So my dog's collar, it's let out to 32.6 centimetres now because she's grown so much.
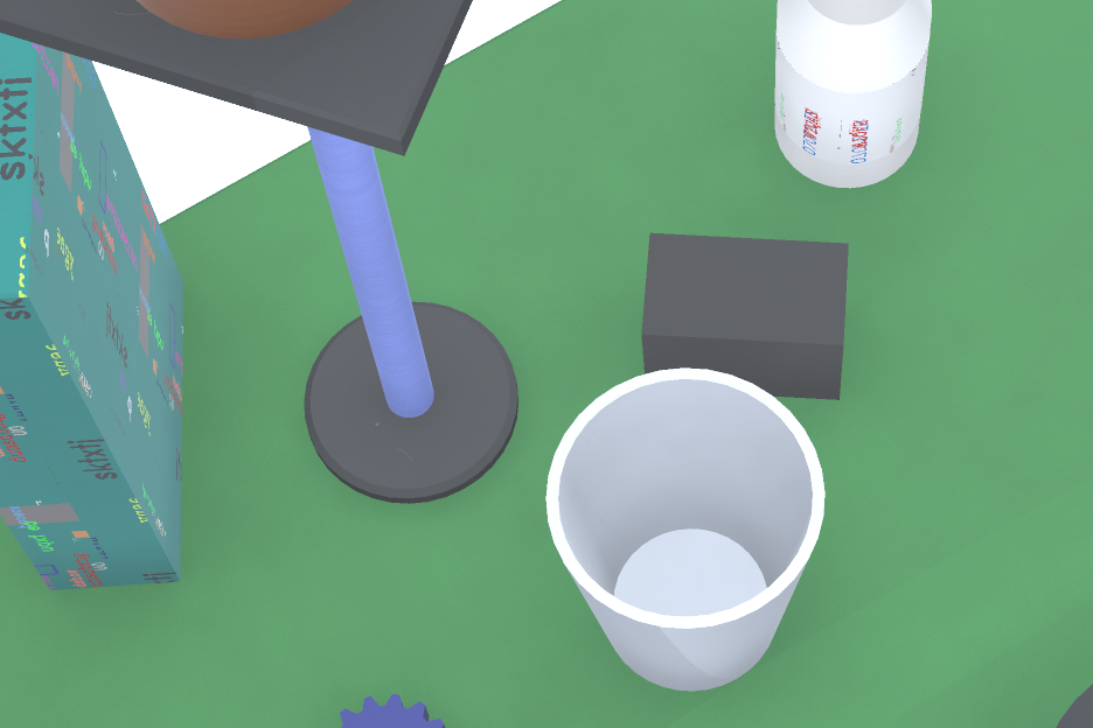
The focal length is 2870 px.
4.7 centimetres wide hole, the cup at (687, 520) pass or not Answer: No
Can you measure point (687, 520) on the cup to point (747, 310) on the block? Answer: Around 6 centimetres
